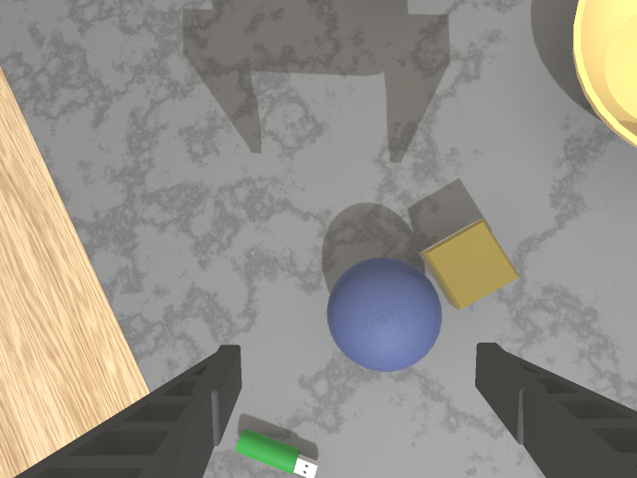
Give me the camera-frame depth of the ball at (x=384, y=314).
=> The depth is 184 millimetres.
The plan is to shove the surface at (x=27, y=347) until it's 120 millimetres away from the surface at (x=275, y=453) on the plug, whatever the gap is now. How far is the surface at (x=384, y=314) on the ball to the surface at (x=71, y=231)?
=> Around 1101 millimetres, point to point.
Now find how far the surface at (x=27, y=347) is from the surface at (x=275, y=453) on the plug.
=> Looks like 1111 millimetres.
